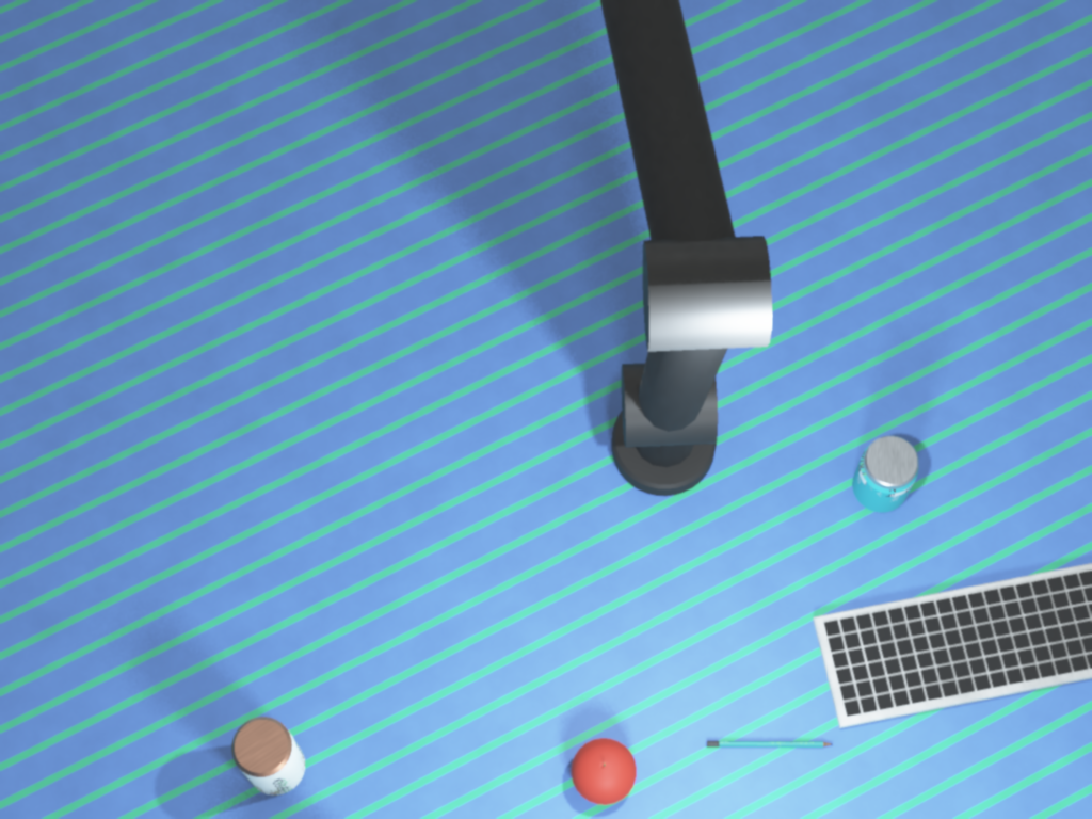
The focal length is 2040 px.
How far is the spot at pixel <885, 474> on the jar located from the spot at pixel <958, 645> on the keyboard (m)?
0.22m

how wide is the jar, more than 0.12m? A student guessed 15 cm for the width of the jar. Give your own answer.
no

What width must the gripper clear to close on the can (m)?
0.06m

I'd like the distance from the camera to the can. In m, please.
2.19m

